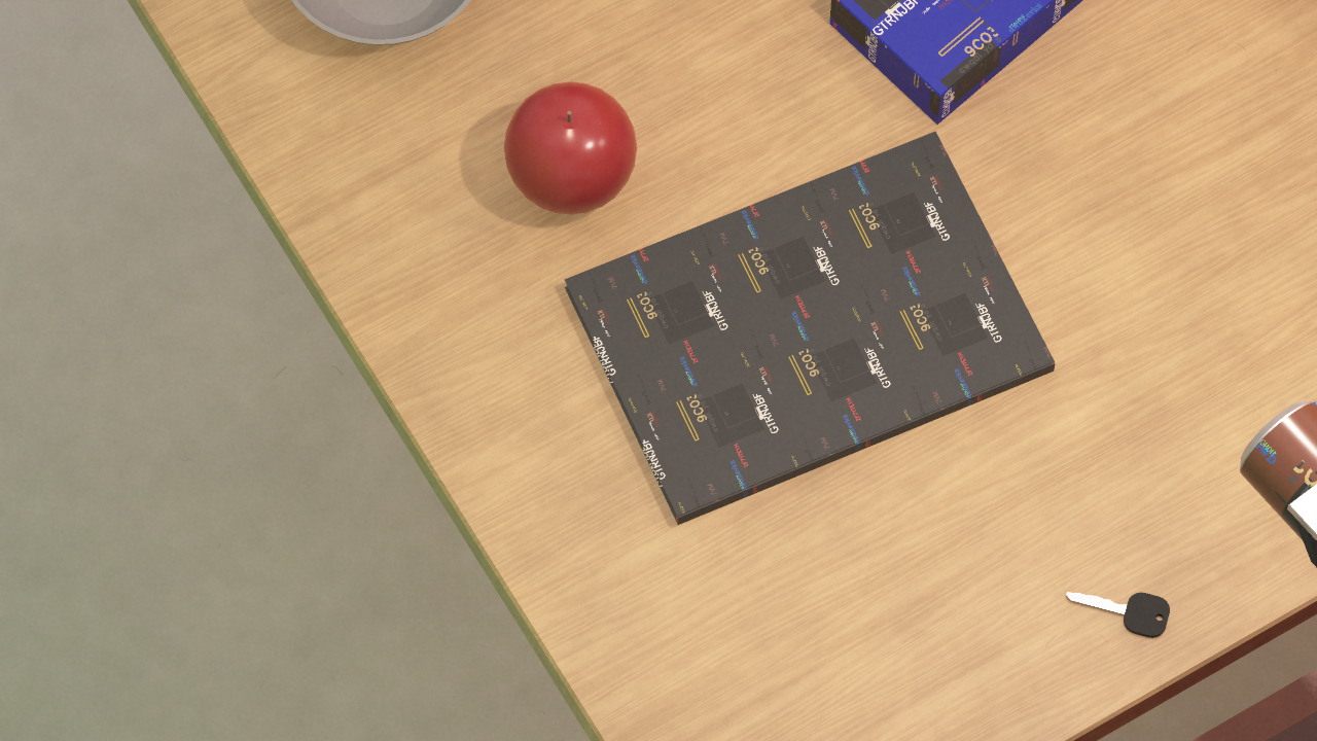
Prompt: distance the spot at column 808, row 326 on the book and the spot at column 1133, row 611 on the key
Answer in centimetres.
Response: 25

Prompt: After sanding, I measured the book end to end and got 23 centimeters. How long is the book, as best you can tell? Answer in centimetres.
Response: 23

